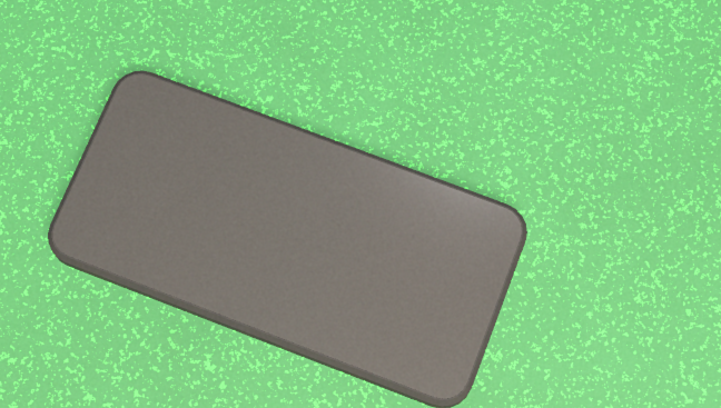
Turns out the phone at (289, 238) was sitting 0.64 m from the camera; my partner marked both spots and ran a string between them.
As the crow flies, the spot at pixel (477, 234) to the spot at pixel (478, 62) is 0.08 m.
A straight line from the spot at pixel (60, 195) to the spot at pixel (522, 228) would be 0.19 m long.
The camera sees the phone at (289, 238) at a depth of 0.64 m.
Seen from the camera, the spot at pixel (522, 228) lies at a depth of 0.64 m.
